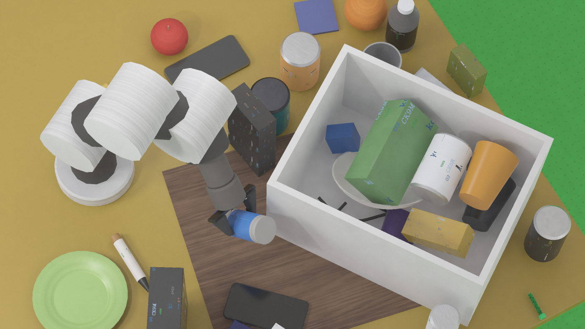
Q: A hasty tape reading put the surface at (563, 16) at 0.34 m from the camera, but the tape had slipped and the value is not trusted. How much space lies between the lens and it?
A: Approx. 4.14 m.
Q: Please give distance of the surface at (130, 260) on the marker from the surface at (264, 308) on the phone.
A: Approx. 0.26 m.
